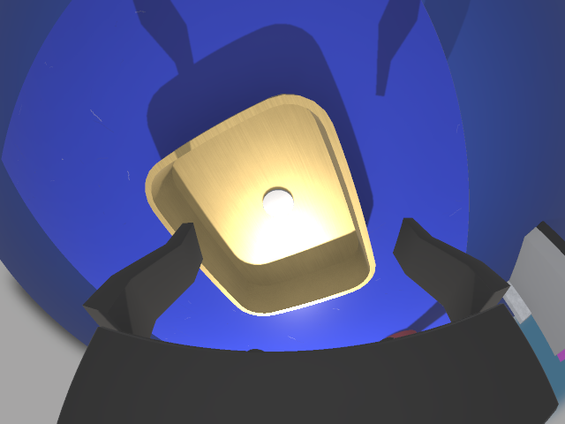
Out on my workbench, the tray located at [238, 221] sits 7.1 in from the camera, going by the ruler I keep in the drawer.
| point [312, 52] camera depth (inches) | 4.6 |
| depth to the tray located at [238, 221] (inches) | 7.1 |
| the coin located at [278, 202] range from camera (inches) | 6.7 |
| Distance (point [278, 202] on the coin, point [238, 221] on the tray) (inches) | 1.5 |
